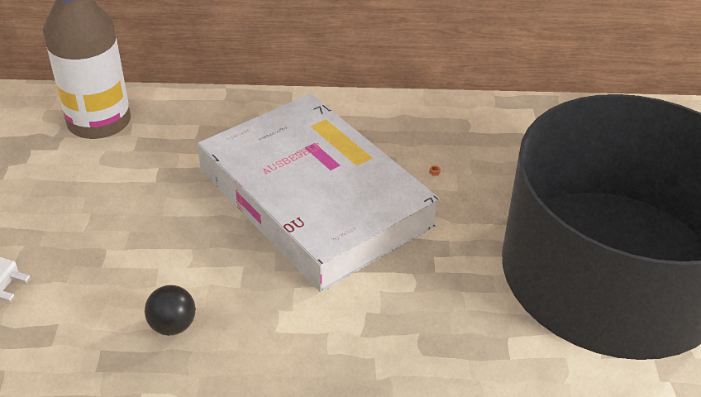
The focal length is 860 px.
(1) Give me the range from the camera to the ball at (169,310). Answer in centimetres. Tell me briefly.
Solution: The camera is 66.5 cm from the ball at (169,310).
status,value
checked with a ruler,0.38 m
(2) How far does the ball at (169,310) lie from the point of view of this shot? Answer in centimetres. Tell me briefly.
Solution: The stated value is 38 cm.
